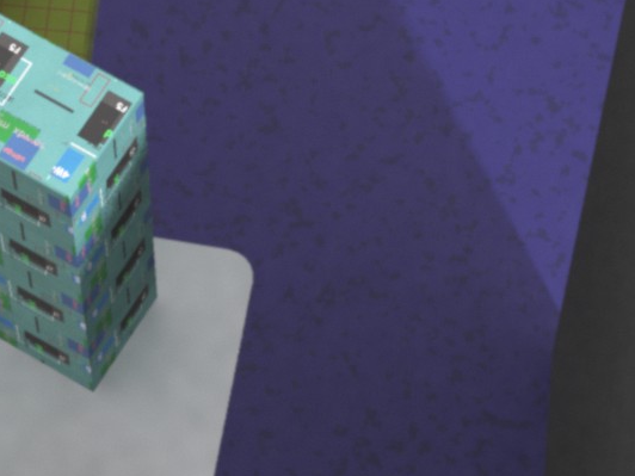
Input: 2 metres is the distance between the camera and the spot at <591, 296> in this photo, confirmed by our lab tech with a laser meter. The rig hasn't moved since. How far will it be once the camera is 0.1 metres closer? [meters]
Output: 1.9 metres
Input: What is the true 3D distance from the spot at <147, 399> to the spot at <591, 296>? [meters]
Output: approximately 0.46 metres
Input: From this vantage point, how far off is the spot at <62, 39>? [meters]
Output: approximately 1.68 metres
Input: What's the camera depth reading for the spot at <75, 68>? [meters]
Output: approximately 1.43 metres
